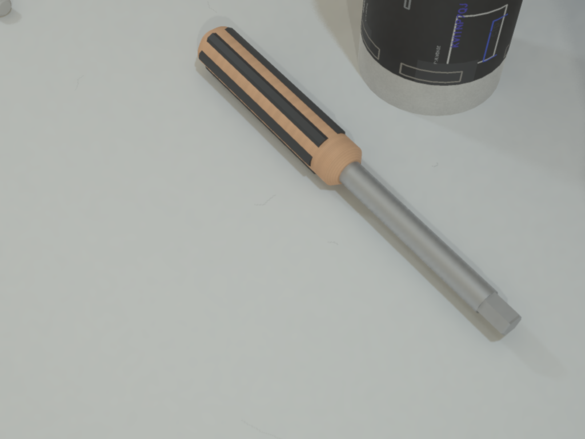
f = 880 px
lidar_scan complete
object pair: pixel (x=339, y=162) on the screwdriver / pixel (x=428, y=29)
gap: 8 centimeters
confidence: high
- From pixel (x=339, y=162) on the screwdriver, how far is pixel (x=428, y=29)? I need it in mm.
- 80 mm
